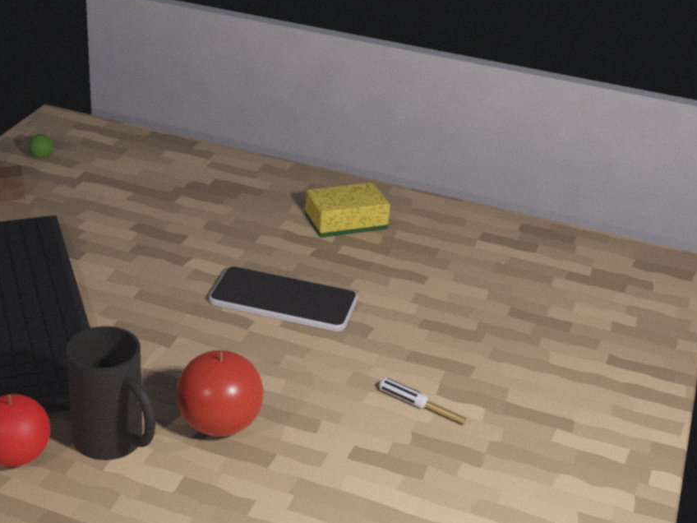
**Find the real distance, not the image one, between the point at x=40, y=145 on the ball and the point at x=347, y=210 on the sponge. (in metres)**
Looks like 0.433 metres.

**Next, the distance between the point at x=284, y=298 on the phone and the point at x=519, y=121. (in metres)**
It comes to 0.513 metres.

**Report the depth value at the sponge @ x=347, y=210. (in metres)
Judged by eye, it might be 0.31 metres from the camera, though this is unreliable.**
The sponge @ x=347, y=210 sits about 1.422 metres away.

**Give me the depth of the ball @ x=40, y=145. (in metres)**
Its depth is about 1.526 metres.

